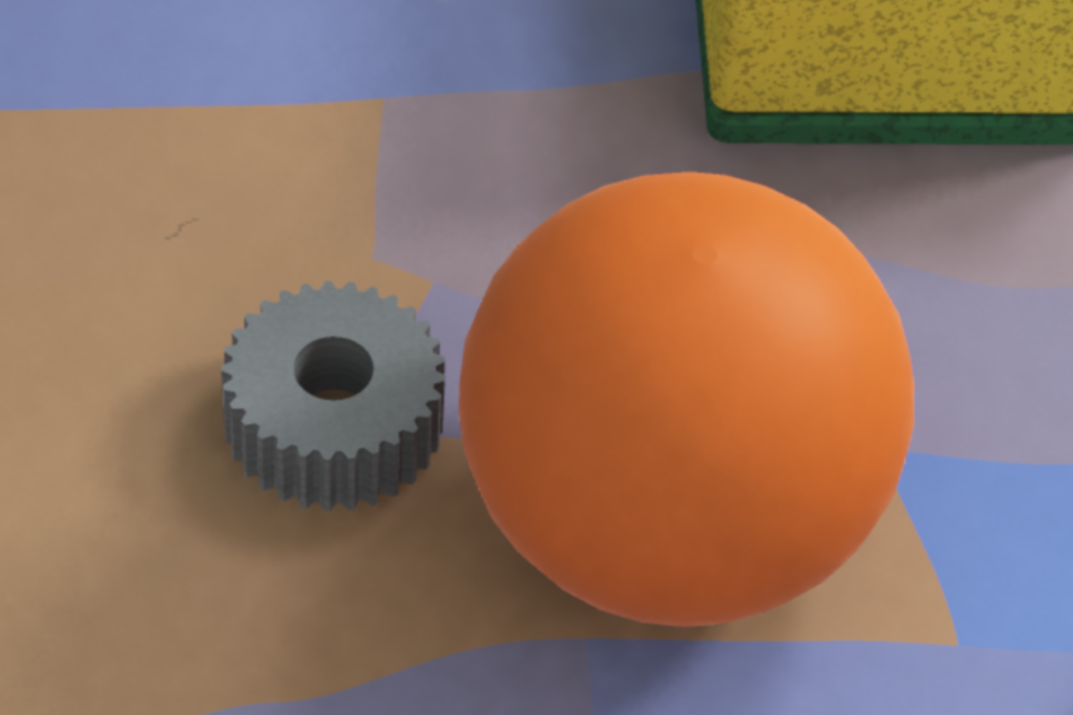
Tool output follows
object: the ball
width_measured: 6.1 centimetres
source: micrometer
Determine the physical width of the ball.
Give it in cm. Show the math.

Real size = 6.1 cm (from the question)
Answer: 6.1 cm
